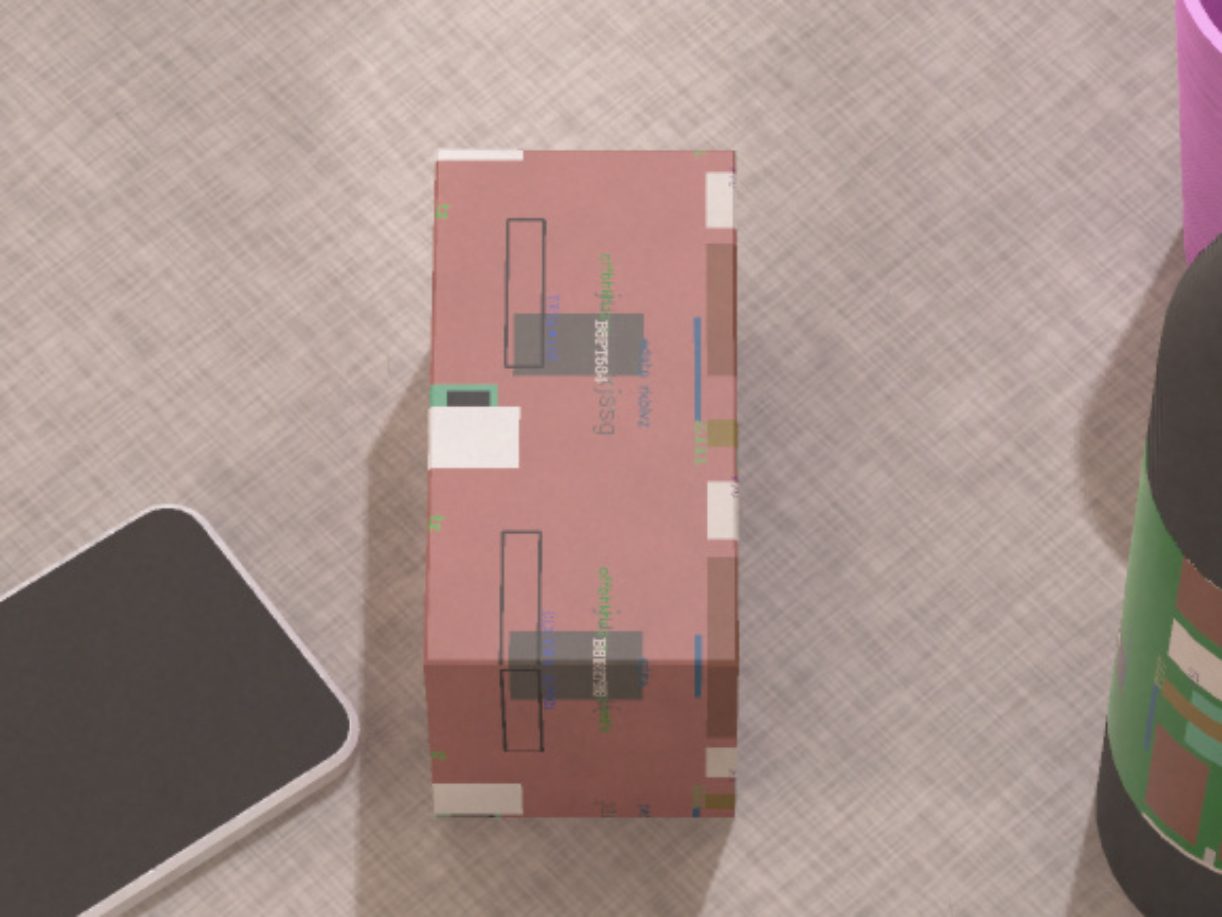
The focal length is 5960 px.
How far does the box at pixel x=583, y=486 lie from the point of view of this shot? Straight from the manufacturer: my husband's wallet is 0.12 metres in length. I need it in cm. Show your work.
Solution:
Physical span ≈ 14.1 cm
Edges: (581, 151), (581, 816)
Apparent span = 816 − 151 = 665 px
Depth = focal length × physical span / apparent span = 5960 × 14.1 / 665 = 126.4 cm
